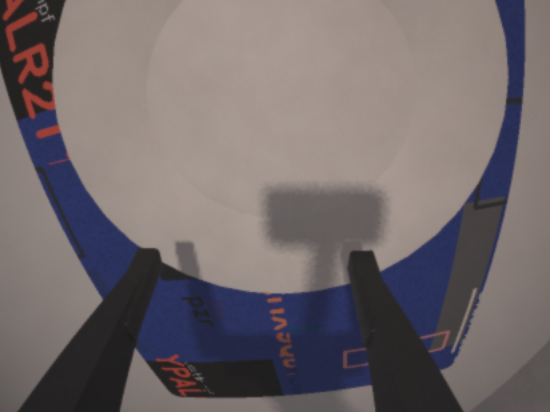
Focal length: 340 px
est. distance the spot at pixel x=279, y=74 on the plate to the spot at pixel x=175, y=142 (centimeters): 6
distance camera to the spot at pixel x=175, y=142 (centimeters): 17
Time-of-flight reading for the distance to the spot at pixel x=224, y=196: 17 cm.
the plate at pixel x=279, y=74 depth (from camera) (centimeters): 14
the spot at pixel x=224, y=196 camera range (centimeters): 17
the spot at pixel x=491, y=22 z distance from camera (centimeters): 11
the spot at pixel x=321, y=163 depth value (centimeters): 16
